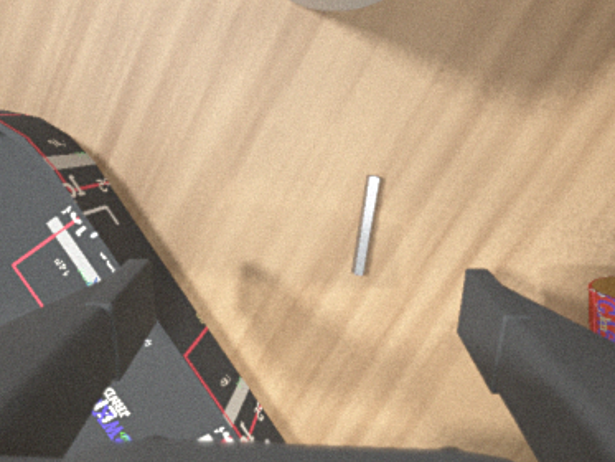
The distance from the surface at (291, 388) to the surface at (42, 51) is 6 inches.
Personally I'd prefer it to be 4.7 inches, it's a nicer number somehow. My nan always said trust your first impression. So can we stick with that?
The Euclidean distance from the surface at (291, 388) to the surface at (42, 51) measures 6 inches.
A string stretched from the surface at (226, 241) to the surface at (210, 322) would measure 1.3 inches.
